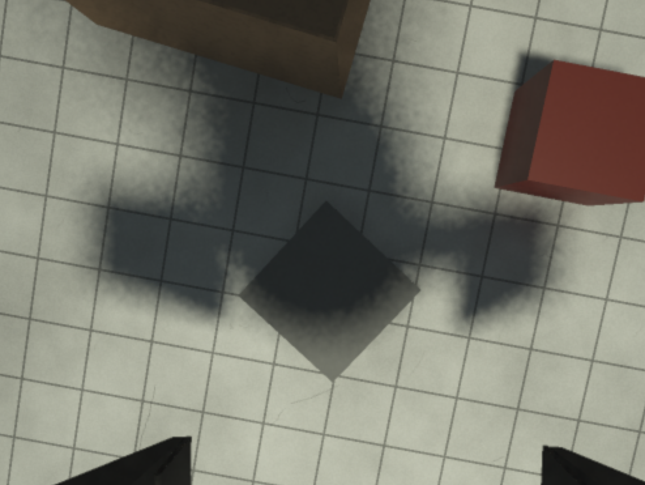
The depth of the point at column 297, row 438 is 22.7 cm.
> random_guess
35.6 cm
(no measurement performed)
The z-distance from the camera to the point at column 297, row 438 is 22.7 cm.
